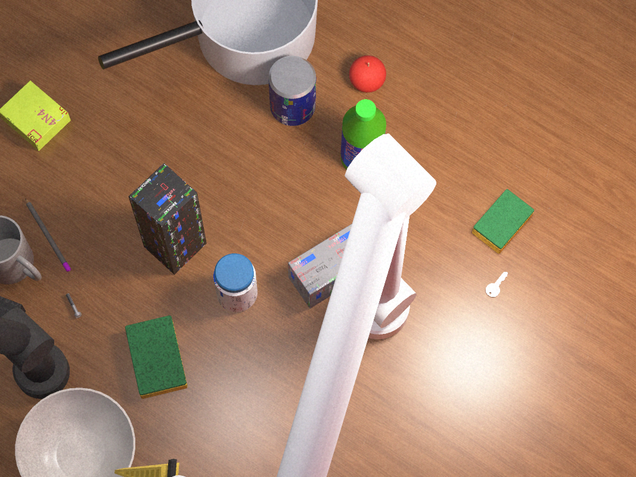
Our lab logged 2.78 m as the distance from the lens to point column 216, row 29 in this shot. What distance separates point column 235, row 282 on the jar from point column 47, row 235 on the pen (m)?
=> I get 0.39 m.
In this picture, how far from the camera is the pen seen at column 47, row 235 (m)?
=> The depth is 2.63 m.
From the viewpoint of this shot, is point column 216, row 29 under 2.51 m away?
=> no
